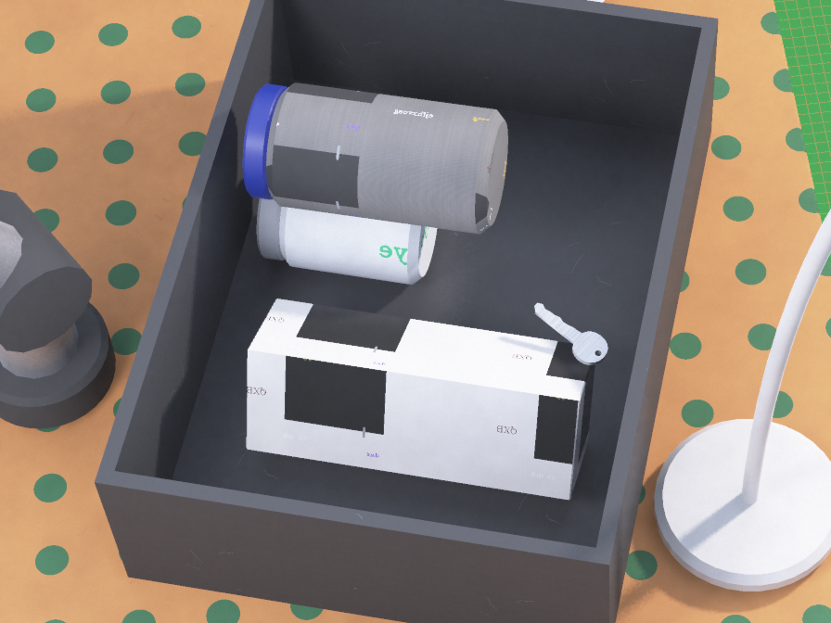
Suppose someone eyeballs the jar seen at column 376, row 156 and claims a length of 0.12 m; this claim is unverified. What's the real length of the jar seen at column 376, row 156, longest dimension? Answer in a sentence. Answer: The overall length of the jar seen at column 376, row 156 works out to 0.16 m.
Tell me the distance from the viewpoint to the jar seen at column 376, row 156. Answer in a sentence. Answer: The distance from the camera to the jar seen at column 376, row 156 is 1.53 m.
